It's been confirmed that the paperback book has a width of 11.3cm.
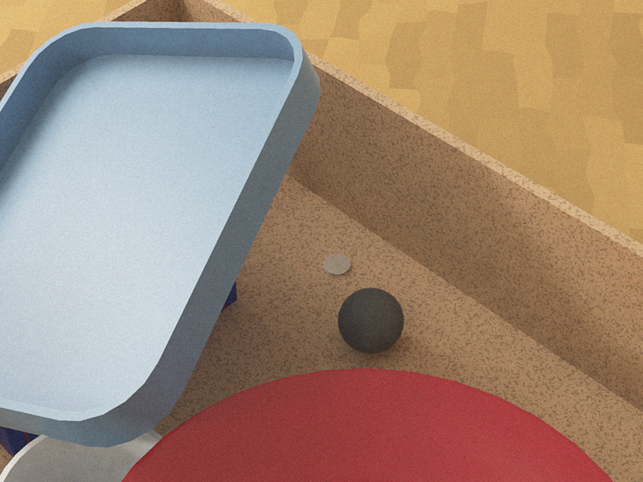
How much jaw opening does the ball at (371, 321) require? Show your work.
Depth ≈ 71.9 cm
Opposite edges: (337, 320), (403, 320)
Span in pixels = 403 - 337 = 66 px
Focal length ≈ 1210 px
Actual span = depth * span in pixels / focal length = 71.9 * 66 / 1210 = 3.9 cm
